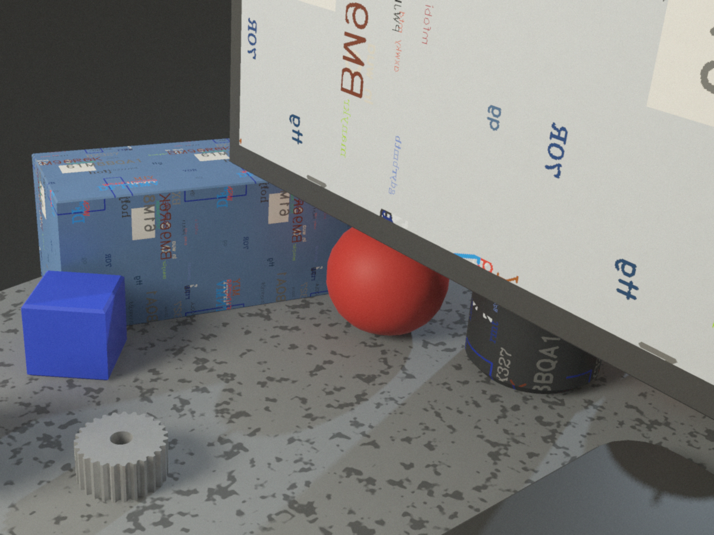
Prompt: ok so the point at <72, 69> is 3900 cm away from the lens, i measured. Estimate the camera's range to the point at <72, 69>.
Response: 3900 cm can't be right. It looks like about 3909 mm.

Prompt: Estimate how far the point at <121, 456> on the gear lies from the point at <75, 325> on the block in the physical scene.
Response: 87 mm.

